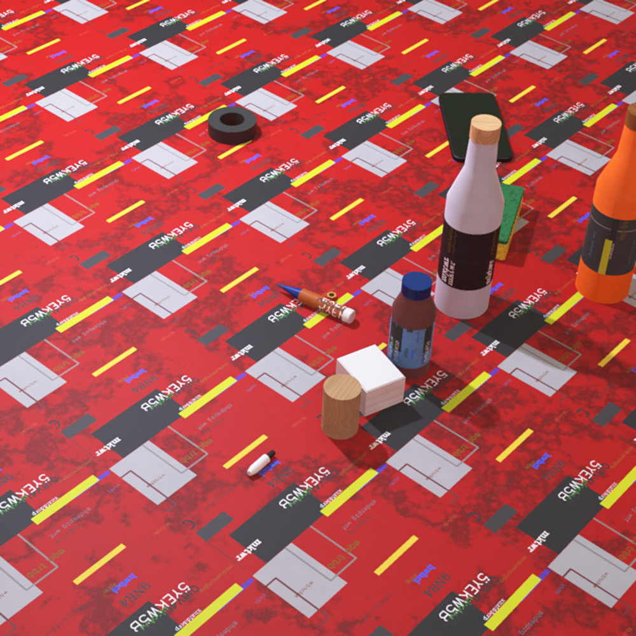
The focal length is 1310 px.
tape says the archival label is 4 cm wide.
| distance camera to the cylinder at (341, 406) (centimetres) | 125 |
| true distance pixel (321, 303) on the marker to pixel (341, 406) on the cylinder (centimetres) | 19 |
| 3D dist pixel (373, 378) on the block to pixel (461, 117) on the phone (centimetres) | 55 |
